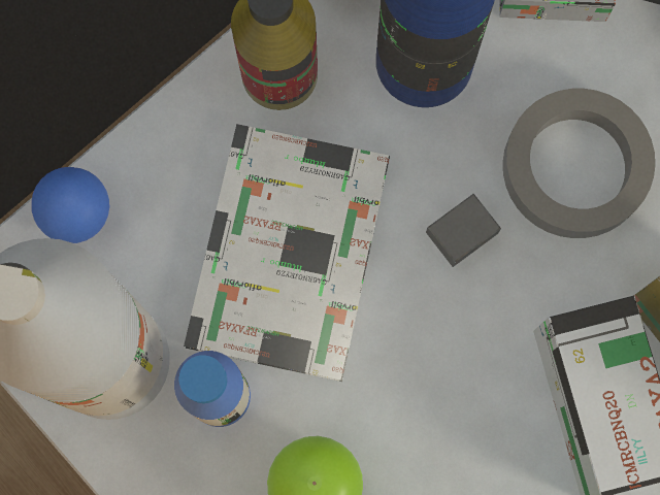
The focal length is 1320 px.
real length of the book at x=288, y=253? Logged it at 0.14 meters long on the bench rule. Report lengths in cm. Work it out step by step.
Real size = 14.0 cm (as stated)
No estimate is needed, so the answer is 14.0 cm.
